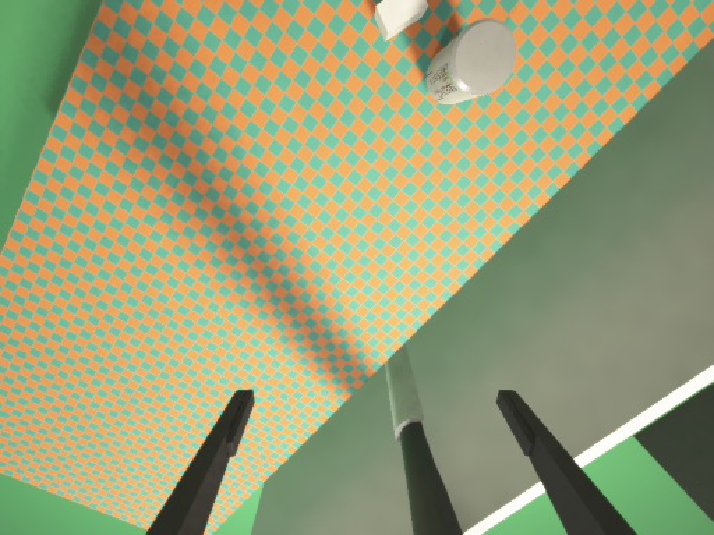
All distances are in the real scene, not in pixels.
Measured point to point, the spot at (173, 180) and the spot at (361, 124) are 289 mm apart.
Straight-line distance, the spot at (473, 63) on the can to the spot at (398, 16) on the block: 124 mm.
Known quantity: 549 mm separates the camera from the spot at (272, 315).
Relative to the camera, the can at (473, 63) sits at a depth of 309 mm.
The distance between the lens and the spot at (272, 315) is 549 mm.
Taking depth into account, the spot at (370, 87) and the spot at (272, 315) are 380 mm apart.
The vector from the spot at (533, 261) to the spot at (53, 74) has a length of 1526 mm.
